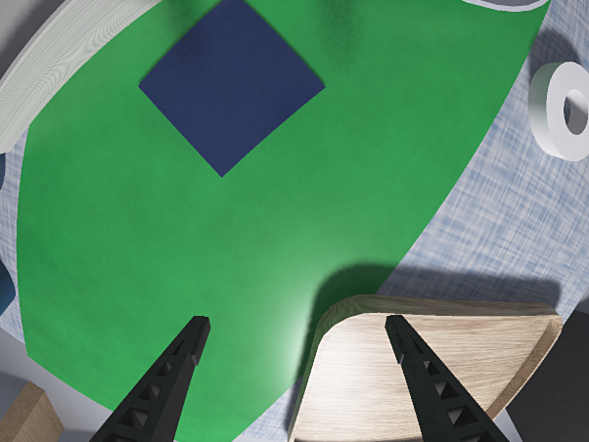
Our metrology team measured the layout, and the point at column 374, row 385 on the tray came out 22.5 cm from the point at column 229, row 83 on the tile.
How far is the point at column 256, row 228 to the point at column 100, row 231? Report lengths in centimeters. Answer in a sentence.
As the crow flies, the point at column 256, row 228 to the point at column 100, row 231 is 10.1 cm.

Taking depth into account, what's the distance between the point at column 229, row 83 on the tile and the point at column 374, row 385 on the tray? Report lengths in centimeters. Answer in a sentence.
The Euclidean distance from the point at column 229, row 83 on the tile to the point at column 374, row 385 on the tray measures 22.5 cm.

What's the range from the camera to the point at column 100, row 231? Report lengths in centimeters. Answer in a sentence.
The range from the camera to the point at column 100, row 231 is 15.7 cm.

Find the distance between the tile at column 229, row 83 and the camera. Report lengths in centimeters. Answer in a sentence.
The tile at column 229, row 83 has a depth from the camera of 12.7 cm.

